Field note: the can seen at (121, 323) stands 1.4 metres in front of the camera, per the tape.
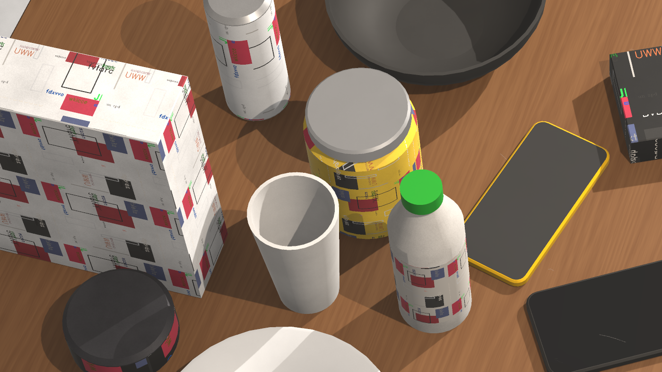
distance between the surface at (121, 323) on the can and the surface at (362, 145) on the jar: 0.18 metres.
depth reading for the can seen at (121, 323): 1.4 metres.
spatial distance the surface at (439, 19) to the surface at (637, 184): 0.18 metres.
